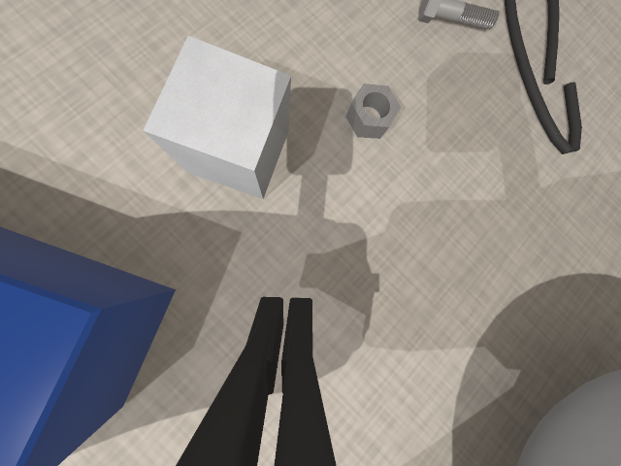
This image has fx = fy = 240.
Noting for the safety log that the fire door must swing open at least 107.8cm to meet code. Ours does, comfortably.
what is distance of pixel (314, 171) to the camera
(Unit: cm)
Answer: 14.6
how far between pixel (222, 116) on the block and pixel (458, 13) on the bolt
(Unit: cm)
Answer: 17.4
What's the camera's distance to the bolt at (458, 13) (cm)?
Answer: 15.9
